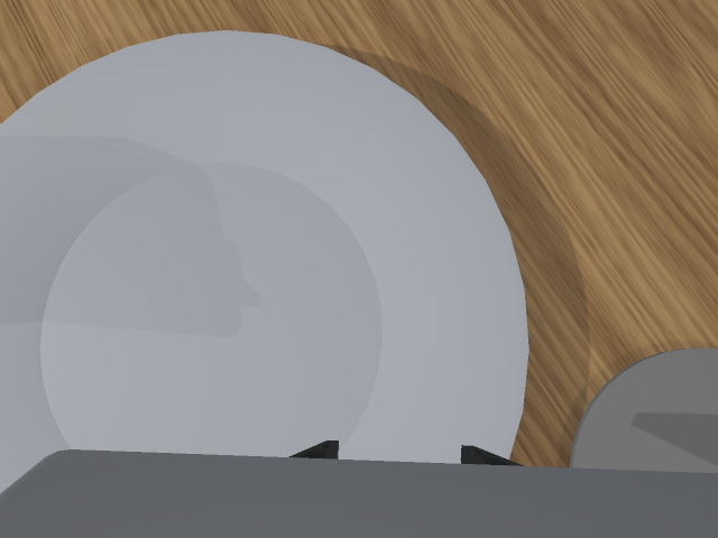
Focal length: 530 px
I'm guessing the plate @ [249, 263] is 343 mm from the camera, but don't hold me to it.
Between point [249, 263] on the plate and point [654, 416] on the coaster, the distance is 162 mm.
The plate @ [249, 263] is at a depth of 213 mm.
